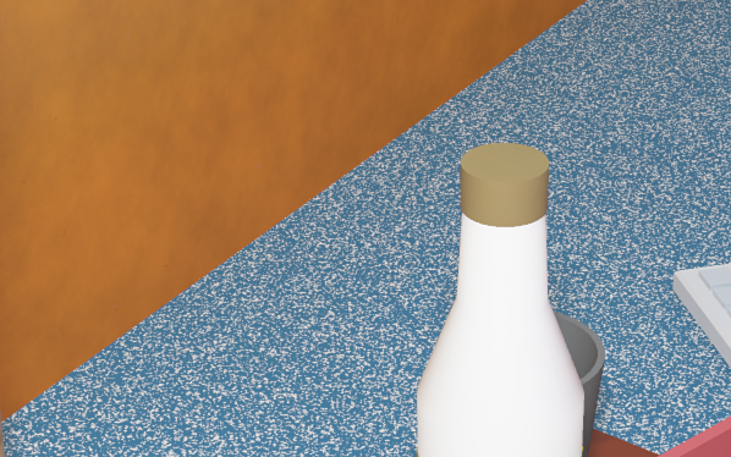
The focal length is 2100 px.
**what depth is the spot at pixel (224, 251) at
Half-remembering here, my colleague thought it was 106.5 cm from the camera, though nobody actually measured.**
133.6 cm.

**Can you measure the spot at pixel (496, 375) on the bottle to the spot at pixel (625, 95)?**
59.8 cm.

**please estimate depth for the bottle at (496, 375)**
72.7 cm.

